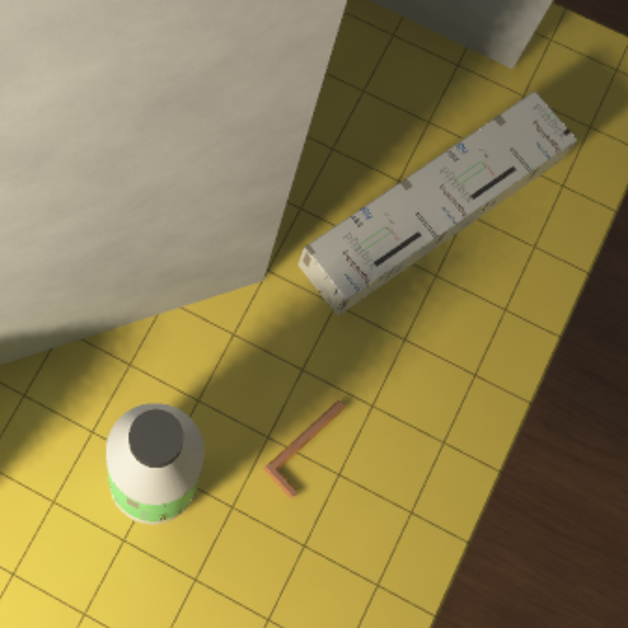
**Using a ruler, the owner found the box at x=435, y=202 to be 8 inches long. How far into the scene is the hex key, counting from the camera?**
33.4 inches

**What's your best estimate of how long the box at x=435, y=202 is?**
8 inches

